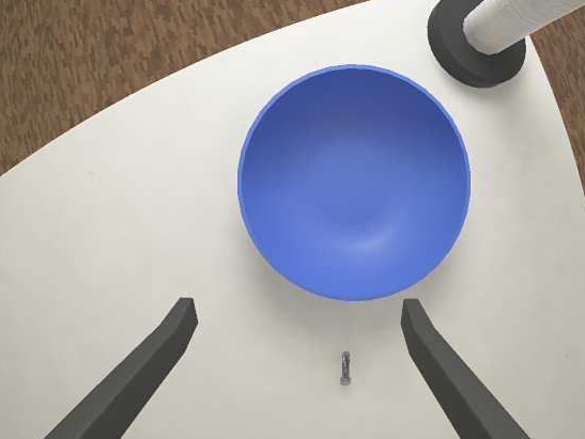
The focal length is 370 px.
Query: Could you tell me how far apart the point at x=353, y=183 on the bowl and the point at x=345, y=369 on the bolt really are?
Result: Measured point to point, the point at x=353, y=183 on the bowl and the point at x=345, y=369 on the bolt are 0.151 m apart.
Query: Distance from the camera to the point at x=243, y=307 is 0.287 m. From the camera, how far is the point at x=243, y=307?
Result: The z-distance from the camera to the point at x=243, y=307 is 0.287 m.
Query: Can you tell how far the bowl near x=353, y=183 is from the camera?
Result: The bowl near x=353, y=183 sits 0.274 m from the camera.
